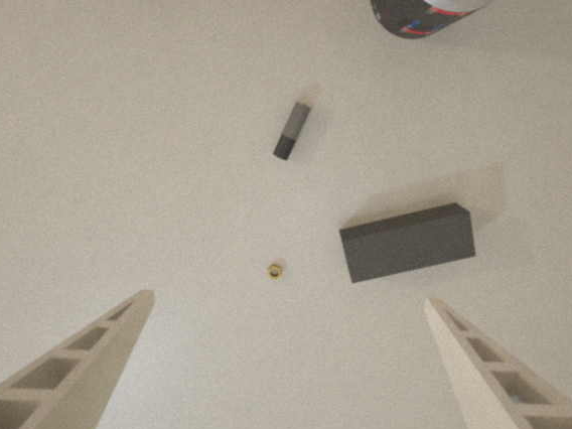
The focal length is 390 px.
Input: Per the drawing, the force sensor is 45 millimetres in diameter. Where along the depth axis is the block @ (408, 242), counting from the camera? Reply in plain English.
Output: Close to 342 millimetres.
